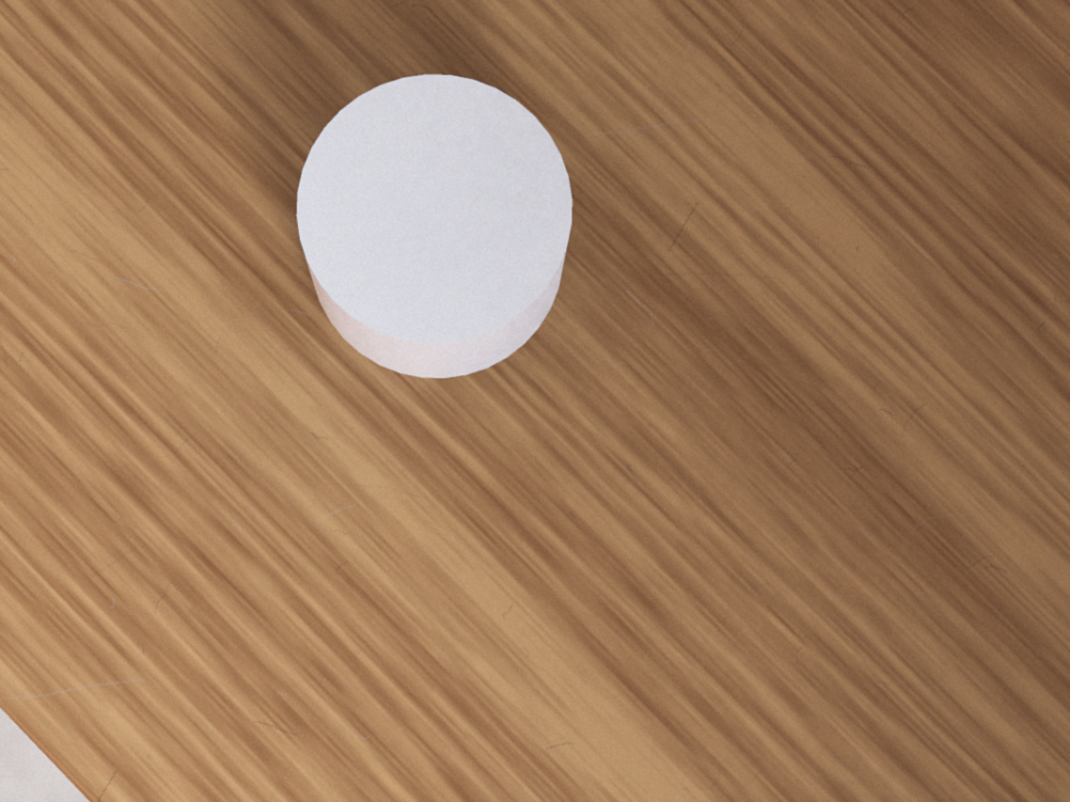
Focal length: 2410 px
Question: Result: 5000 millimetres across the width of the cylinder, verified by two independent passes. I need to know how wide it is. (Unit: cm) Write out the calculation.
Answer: 5000 millimetres can't be right, so I'll go by the picture.
Depth ≈ 47.3 cm
Edge pixels: (297, 198), (565, 252)
Size in pixels = √((565 - 297)² + (252 - 198)²) = 273 px
Physical size = depth · size in pixels / focal length = 47.3 · 273 / 2410 = 5.4 cm
